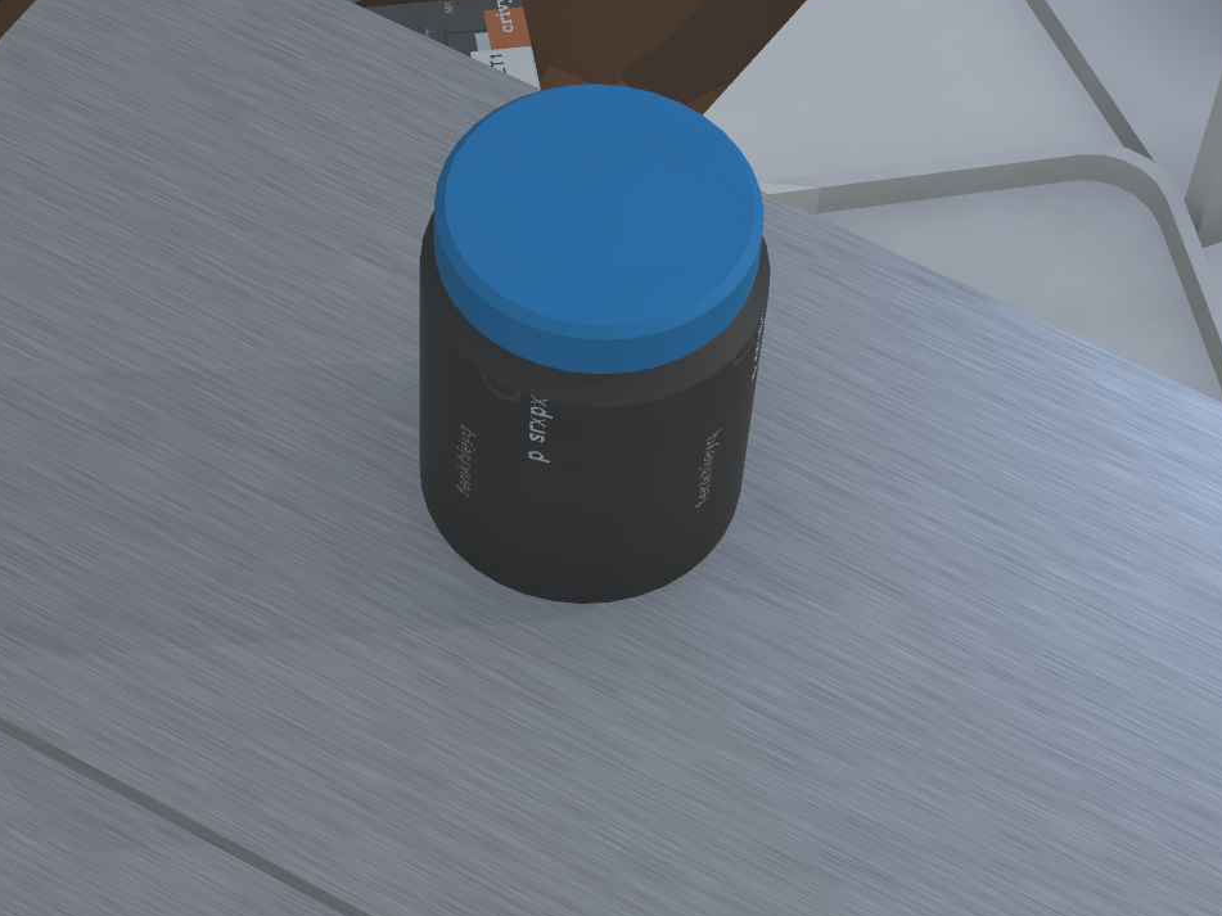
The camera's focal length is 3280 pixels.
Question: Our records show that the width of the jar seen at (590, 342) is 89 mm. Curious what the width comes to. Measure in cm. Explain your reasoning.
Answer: Physical size ≈ 8.9 cm (from the question)
There's nothing to calculate: the width is 8.9 cm.
